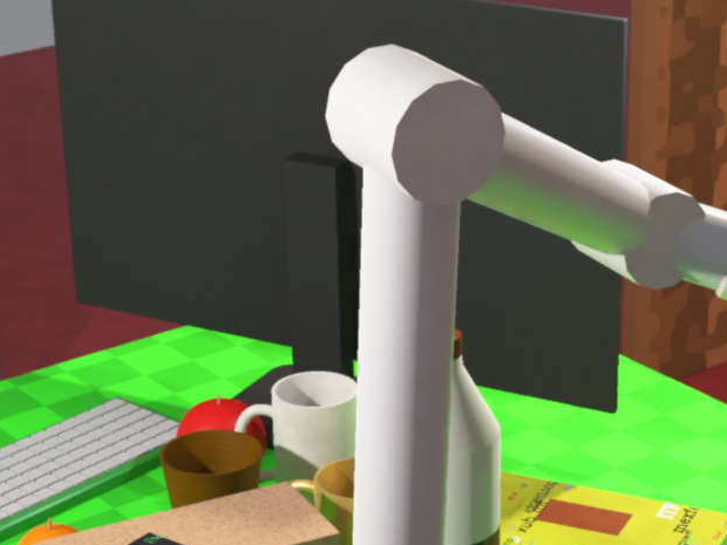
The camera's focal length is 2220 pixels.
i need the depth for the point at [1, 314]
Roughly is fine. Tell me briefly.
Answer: 4.9 m.
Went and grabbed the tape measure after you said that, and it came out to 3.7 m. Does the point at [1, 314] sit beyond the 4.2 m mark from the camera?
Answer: No
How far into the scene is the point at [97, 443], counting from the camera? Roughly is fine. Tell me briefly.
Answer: It's 1.6 m away.
